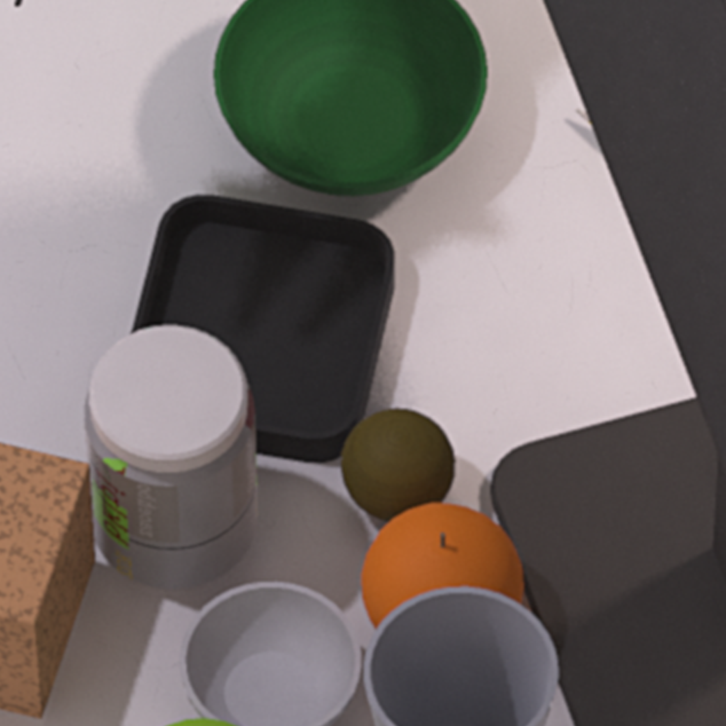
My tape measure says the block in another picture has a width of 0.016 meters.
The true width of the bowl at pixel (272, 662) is 0.08 meters.
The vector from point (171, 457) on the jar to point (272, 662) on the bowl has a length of 0.13 meters.
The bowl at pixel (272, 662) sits 4.11 meters from the camera.
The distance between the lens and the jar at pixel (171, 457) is 4.03 meters.
